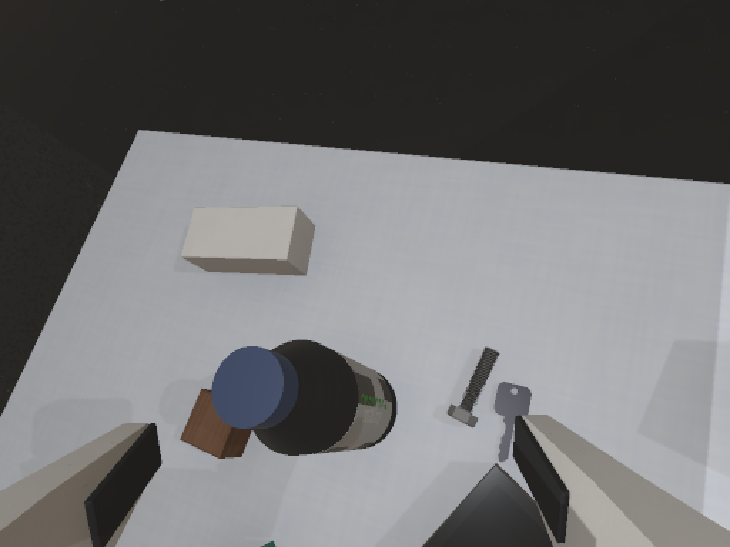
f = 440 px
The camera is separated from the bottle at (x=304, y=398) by 17.8 cm.
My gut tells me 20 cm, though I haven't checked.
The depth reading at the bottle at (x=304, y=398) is 17.8 cm.
